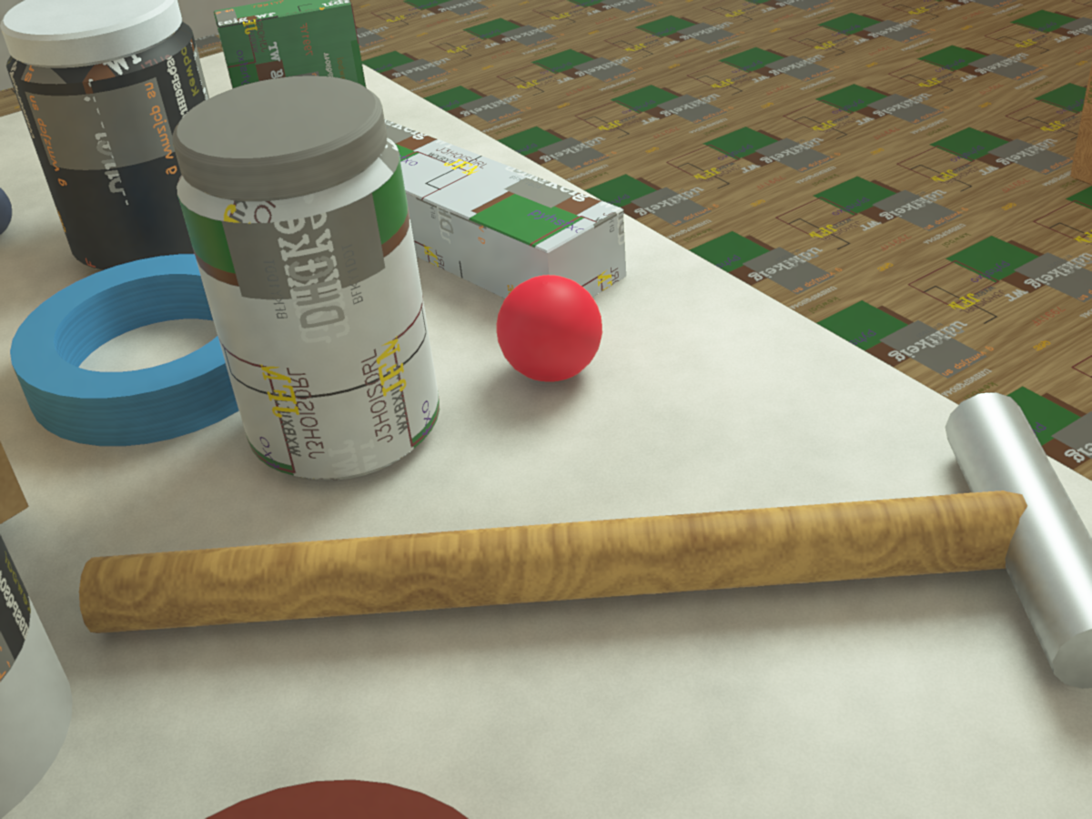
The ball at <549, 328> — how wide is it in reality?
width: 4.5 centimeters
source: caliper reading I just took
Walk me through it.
Physical span = 4.5 cm (from the question)
So the width is 4.5 cm.
